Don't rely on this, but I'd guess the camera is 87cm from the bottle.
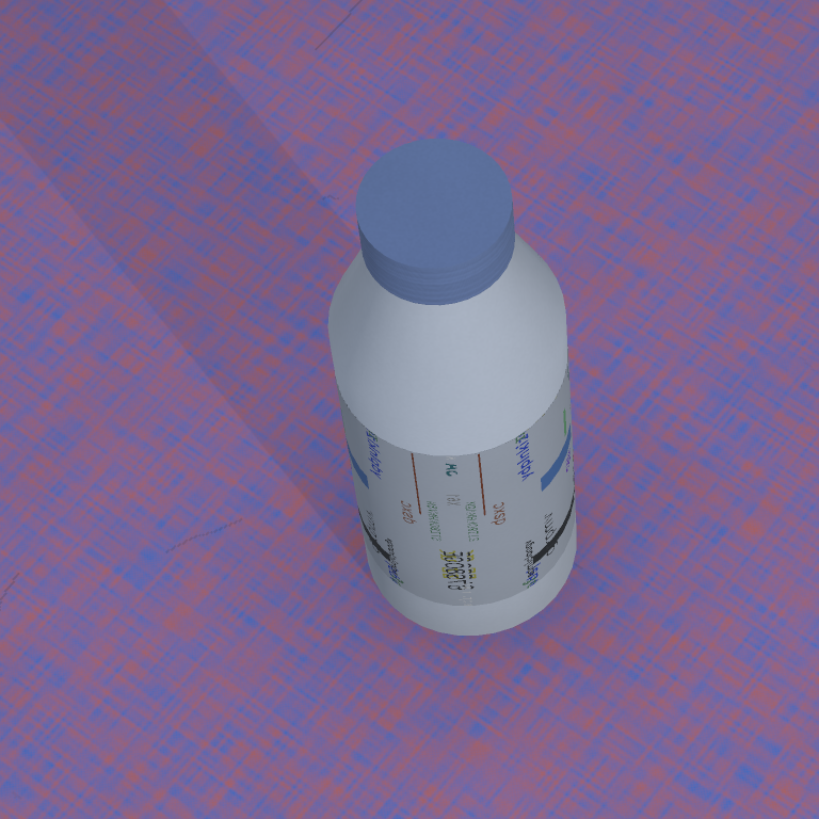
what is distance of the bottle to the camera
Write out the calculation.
Physical span ≈ 4.7 cm
Opposite edges: (341, 405), (568, 368)
Apparent span = √((568 - 341)² + (405 - 368)²) = 230 px
Focal length ≈ 3070 px
Depth = focal length · physical span / apparent span = 3070 · 4.7 / 230 = 62.7 cm
